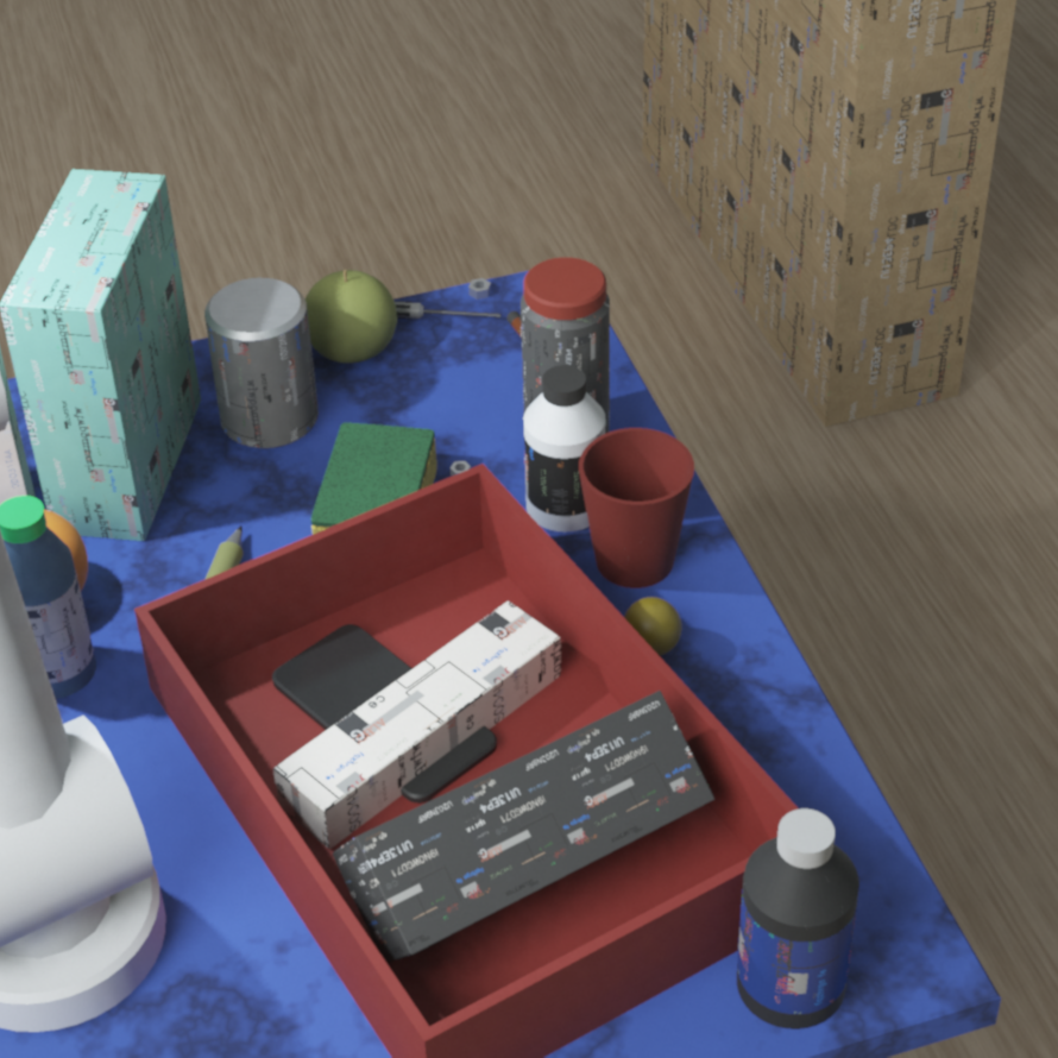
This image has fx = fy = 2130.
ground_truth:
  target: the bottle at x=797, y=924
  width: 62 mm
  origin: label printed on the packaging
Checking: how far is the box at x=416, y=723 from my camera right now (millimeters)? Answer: Roughly 1333 mm
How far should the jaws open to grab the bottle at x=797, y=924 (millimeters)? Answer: 62 mm
